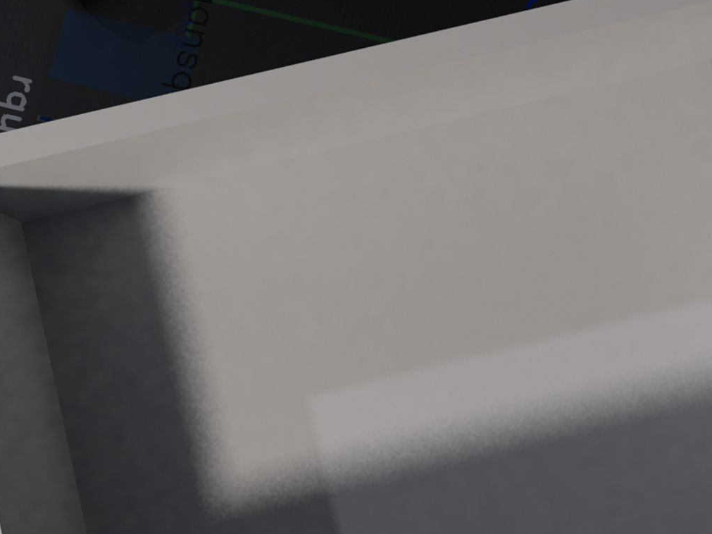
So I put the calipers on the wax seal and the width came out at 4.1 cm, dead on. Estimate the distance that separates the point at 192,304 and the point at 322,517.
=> 7.1 cm.
